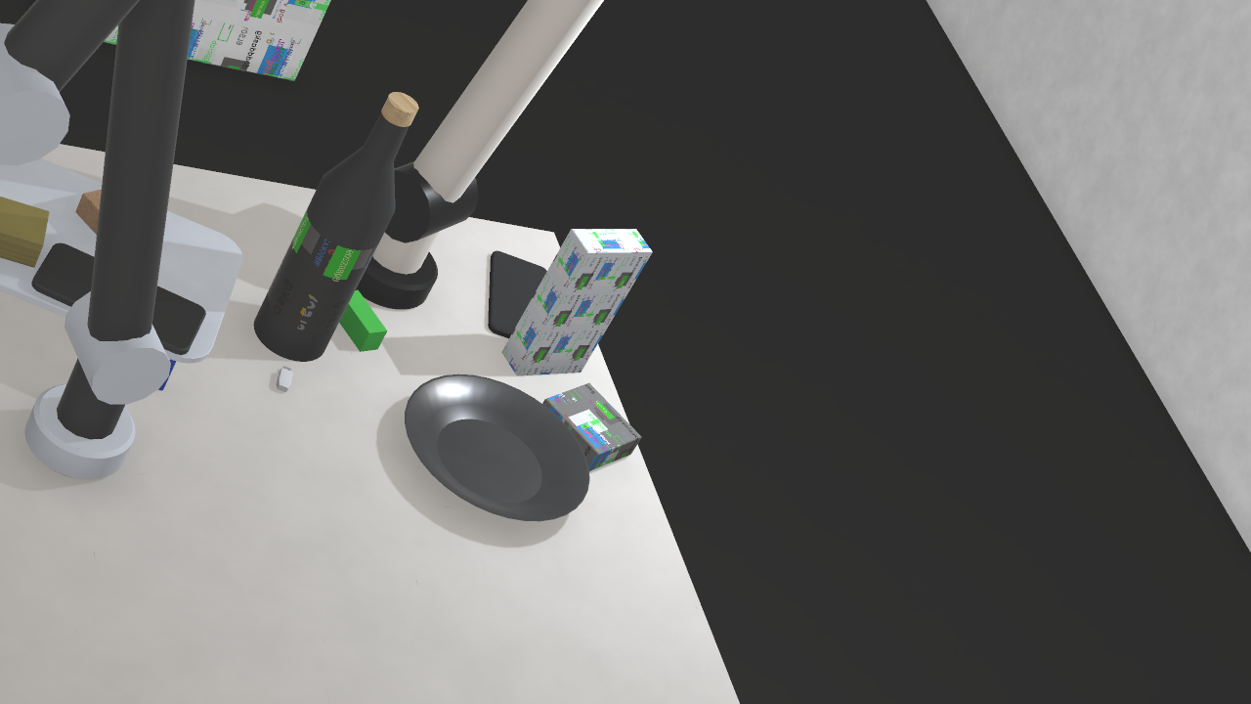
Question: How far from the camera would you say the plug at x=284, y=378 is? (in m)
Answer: 2.19 m

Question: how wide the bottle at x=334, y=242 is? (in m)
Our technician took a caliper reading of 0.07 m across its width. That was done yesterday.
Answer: 0.07 m

